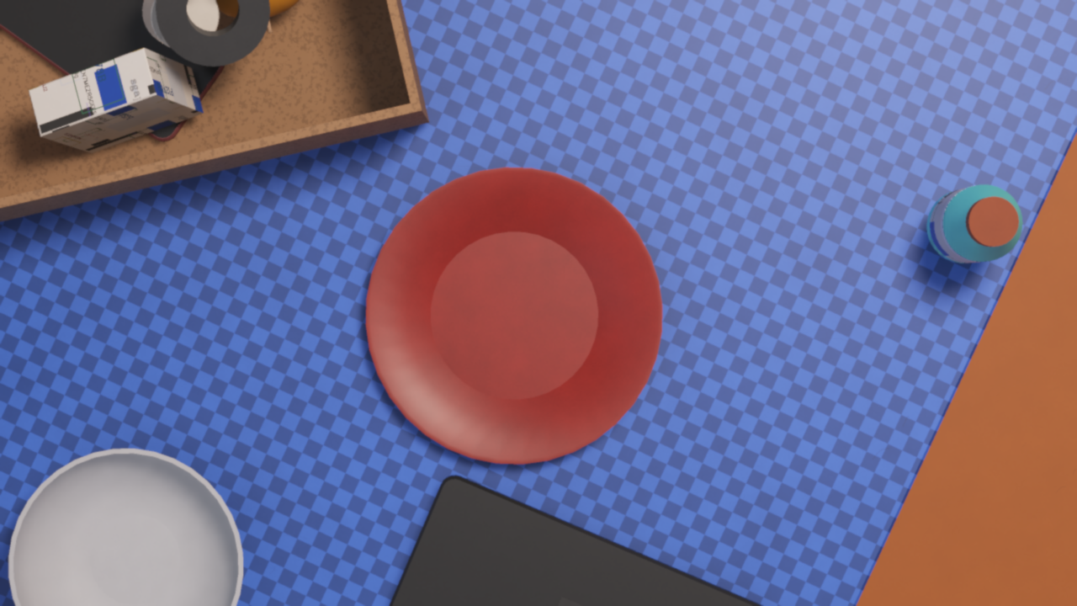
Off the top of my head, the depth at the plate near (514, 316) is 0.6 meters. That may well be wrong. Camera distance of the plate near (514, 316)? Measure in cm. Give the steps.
True span: about 18.8 cm
Edge pixels: (373, 362), (653, 269)
Apparent span = sqrt((653 - 373)^2 + (362 - 269)^2) = 295 px
Focal length: about 2840 px
Distance from the camera = focal length * true span / apparent span = 2840 * 18.8 / 295 = 181.0 cm
